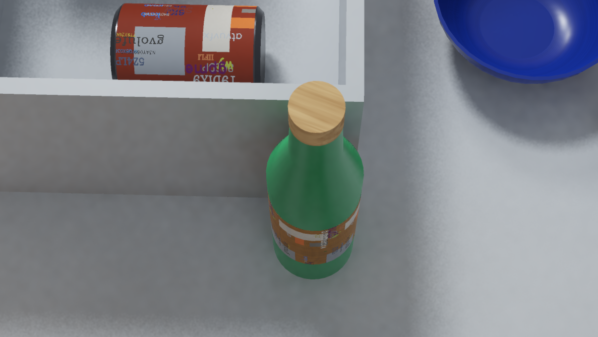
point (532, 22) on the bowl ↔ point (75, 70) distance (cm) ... 37.4
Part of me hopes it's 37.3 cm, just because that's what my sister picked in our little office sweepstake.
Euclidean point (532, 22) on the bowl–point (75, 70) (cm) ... 37.4
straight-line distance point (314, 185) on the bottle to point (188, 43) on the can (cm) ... 19.4
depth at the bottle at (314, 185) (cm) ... 53.5
